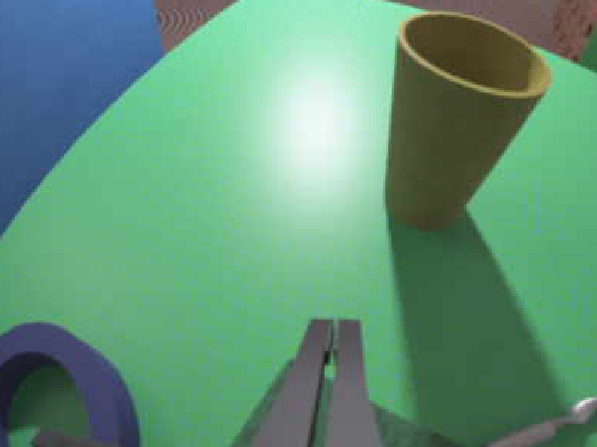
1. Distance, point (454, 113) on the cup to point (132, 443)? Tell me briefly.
Point (454, 113) on the cup and point (132, 443) are 20.4 cm apart.
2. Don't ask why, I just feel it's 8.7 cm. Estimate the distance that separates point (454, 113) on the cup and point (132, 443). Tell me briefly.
Taking depth into account, point (454, 113) on the cup and point (132, 443) are 20.4 cm apart.
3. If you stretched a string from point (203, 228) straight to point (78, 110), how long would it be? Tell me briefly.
The 3D distance between point (203, 228) and point (78, 110) comes to 44.6 cm.
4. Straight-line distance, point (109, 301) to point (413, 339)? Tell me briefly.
Measured in 3D, the distance from point (109, 301) to point (413, 339) is 17 cm.
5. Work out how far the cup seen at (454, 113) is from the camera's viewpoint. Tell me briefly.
The distance from the camera to the cup seen at (454, 113) is 14 cm.
